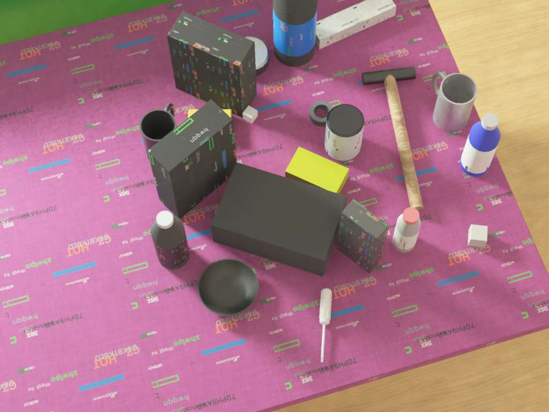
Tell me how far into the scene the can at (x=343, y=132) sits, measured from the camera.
2.07 m
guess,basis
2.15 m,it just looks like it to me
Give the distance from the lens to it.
2.07 m
